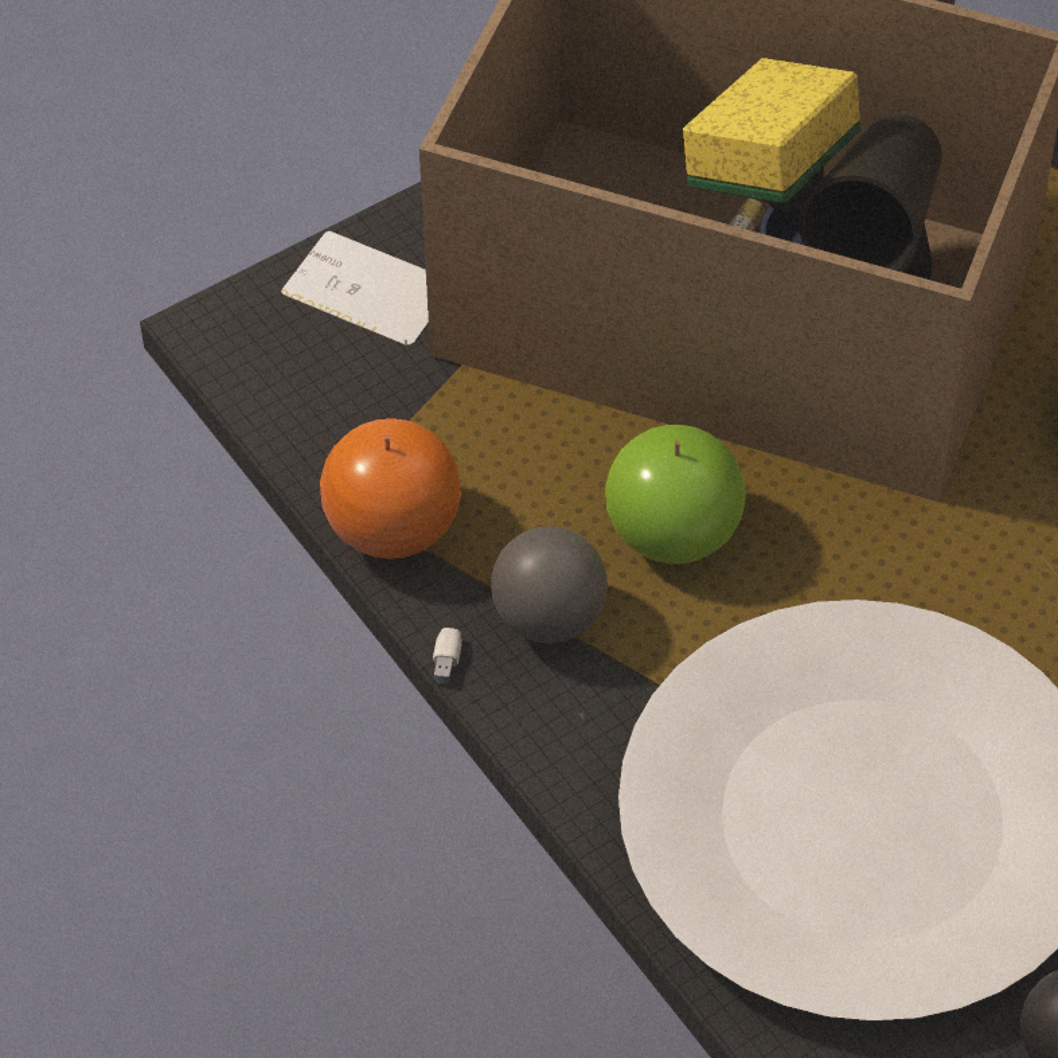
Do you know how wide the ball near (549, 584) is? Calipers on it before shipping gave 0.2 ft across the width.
0.2 ft
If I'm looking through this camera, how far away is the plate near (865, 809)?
5.7 ft
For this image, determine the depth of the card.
6.4 ft
